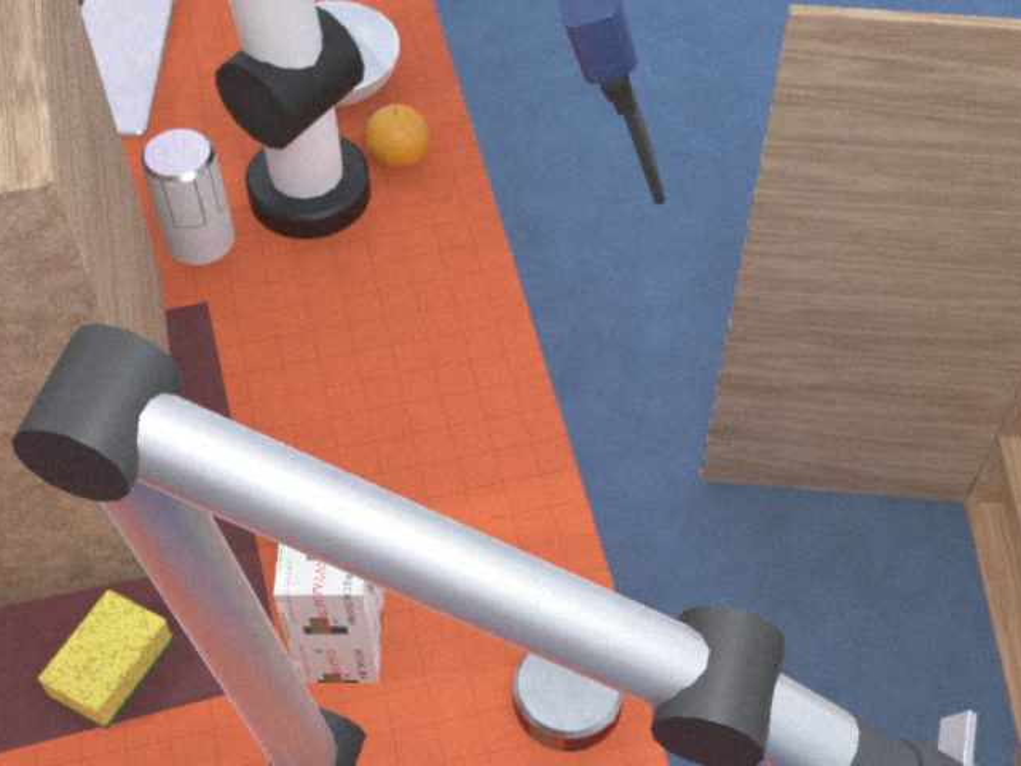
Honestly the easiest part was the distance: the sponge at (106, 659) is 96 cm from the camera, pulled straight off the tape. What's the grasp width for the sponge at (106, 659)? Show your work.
Distance from the camera = 96.0 cm (from the question)
Endpoints: (73, 633), (141, 684)
Apparent span = √((141 - 73)² + (684 - 633)²) = 85 px
Focal length ≈ 1460 px
True span = distance from the camera · apparent span / focal length = 96.0 · 85 / 1460 = 5.6 cm
